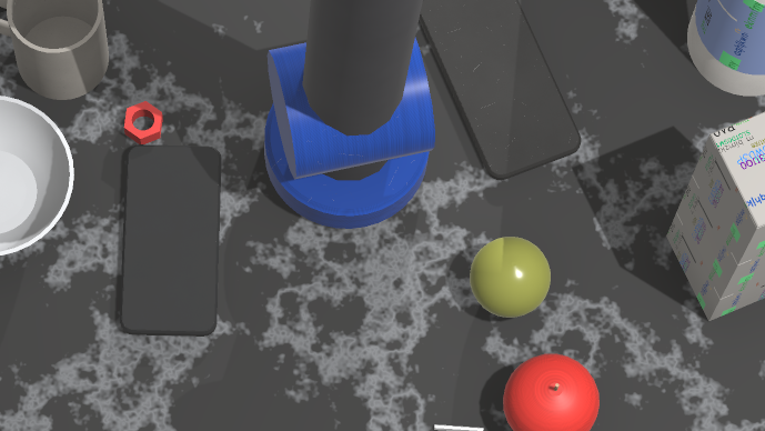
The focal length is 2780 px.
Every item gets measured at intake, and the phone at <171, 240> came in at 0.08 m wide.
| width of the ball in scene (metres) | 0.07 |
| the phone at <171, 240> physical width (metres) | 0.08 |
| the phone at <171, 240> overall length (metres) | 0.17 |
